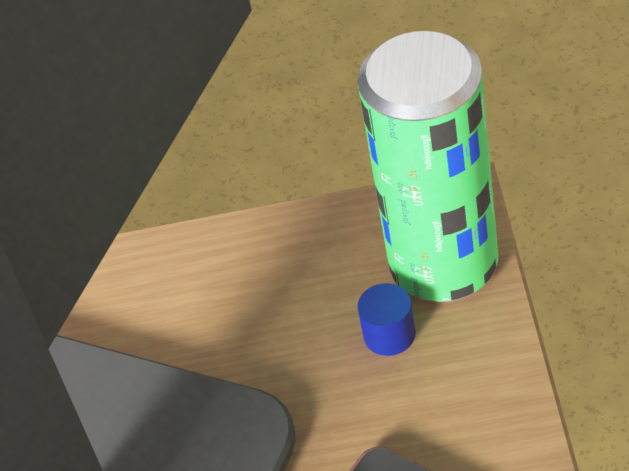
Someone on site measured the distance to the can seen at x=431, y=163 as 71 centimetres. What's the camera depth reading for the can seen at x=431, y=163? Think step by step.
Depth ≈ 71.0 cm (from the question)
Answer: 71.0 cm
